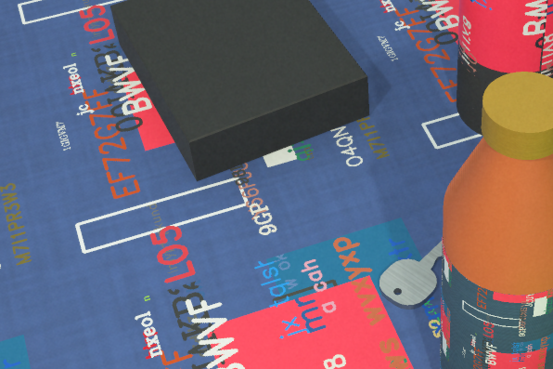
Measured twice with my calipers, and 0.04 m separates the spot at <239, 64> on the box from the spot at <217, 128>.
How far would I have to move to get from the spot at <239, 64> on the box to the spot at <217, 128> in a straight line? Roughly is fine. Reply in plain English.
I get 0.04 m.
